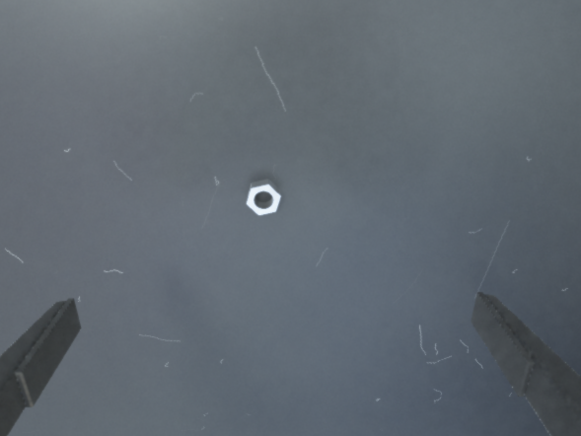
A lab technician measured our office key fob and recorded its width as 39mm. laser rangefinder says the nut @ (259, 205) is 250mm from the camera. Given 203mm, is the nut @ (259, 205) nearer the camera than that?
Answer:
No.
